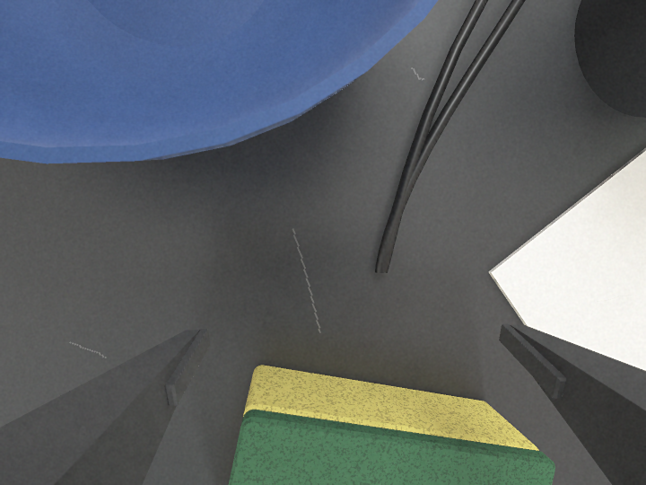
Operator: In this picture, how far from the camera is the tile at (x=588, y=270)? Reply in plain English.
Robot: Roughly 14.6 cm from the viewpoint.
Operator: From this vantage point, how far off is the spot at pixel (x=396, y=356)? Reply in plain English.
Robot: It's 14 cm away.
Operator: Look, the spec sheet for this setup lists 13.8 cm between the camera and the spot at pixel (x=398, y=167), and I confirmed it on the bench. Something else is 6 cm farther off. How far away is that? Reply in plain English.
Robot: That comes to 19.8 cm.
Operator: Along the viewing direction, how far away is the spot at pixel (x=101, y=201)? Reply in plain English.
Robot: The depth is 12.6 cm.
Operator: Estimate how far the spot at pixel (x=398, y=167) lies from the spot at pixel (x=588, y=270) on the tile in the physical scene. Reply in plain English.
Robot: It comes to 10 cm.
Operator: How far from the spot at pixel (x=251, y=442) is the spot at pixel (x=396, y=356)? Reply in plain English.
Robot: It comes to 7.1 cm.
